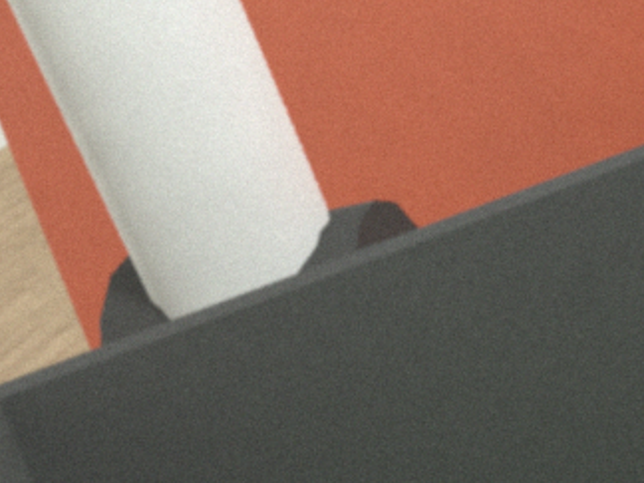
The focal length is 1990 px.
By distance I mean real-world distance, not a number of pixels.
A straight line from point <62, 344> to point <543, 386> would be 370.4 cm long.
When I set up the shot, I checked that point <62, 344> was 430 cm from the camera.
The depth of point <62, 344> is 430 cm.
